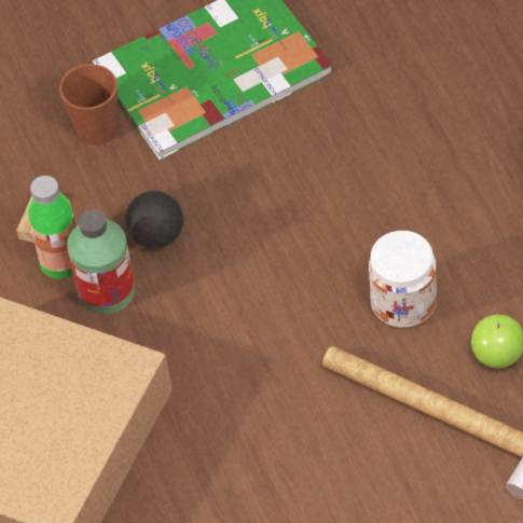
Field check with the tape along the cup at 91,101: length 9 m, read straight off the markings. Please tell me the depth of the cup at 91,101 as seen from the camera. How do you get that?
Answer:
9 m can't be right, so I'll go by the picture.
Real size ≈ 9.4 cm
Edge pixels: (88, 64), (88, 143)
Size in the image = 143 - 64 = 79 px
Focal length ≈ 2730 px
Distance from the camera = focal length · real size / size in the image = 2730 · 9.4 / 79 = 324.8 cm
